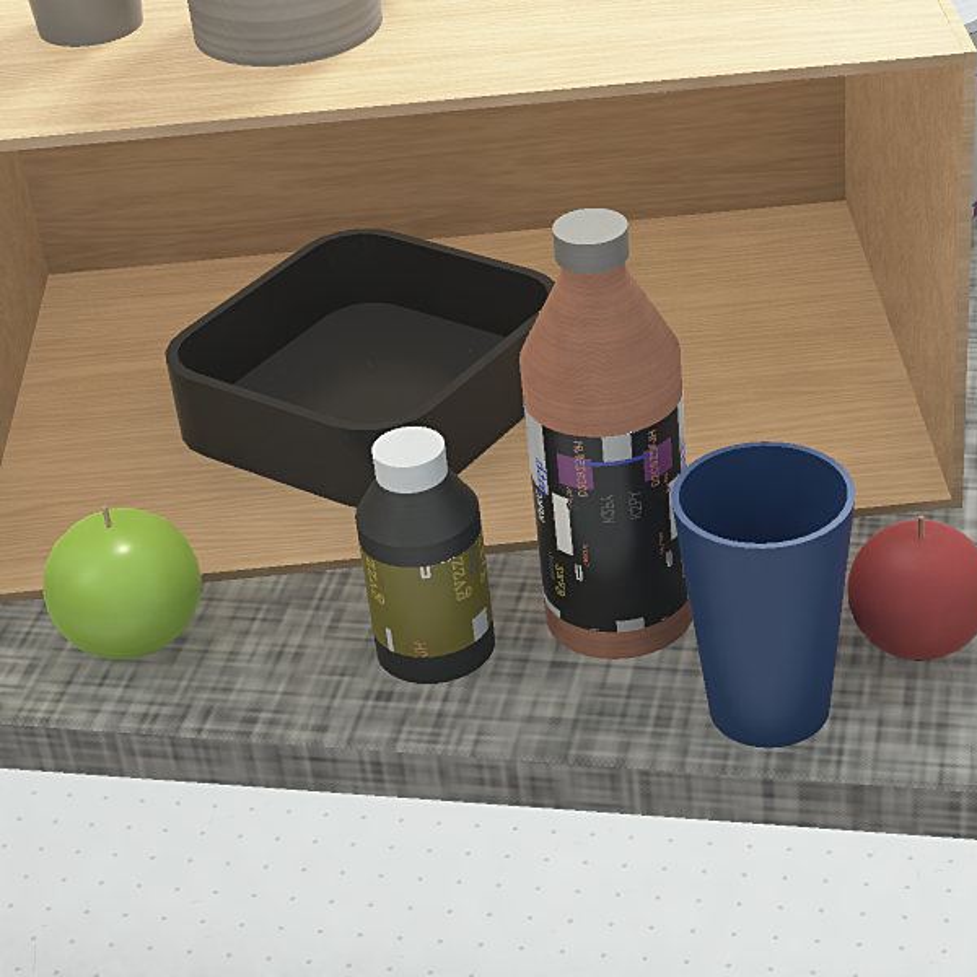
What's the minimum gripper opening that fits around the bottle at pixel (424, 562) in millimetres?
51 millimetres
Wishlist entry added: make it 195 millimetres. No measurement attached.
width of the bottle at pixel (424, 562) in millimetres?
51 millimetres
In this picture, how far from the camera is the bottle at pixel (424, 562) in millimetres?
936 millimetres
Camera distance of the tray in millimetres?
1180 millimetres
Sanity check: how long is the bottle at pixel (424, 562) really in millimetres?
113 millimetres
